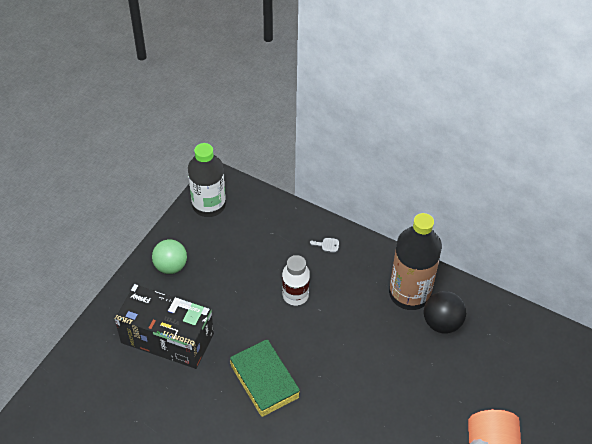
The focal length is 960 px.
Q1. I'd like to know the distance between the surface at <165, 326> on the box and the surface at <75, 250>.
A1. They're about 1.02 m apart.

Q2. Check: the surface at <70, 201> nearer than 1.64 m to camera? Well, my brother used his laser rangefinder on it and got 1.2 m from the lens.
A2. Yes.

